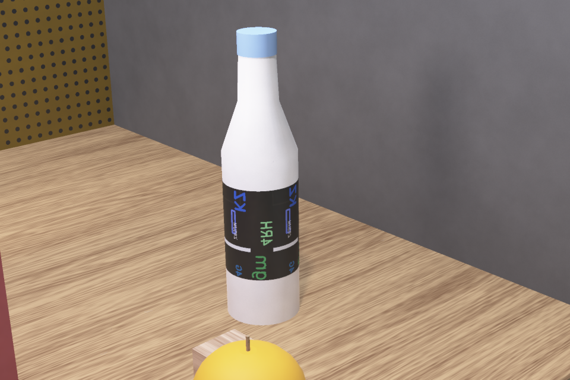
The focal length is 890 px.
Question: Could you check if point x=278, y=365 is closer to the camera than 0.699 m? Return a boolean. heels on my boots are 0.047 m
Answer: True

